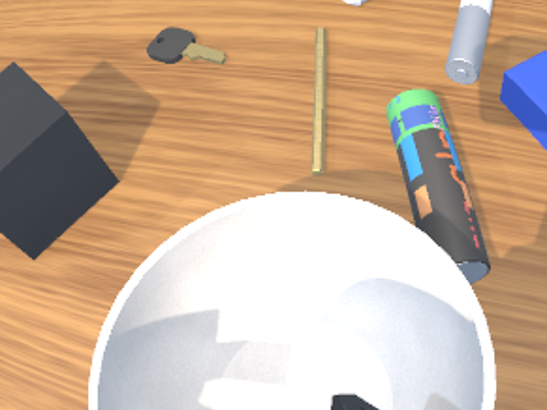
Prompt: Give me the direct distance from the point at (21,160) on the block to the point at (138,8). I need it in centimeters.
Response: 13.9 cm

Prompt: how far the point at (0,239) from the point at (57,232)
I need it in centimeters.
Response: 3.2 cm

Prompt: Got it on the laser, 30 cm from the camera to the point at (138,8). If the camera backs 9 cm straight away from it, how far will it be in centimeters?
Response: 39 cm

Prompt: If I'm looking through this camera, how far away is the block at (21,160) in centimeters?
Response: 19.6 cm

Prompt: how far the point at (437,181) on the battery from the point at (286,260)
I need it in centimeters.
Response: 5.6 cm

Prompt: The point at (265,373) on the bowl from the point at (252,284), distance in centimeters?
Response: 2.9 cm

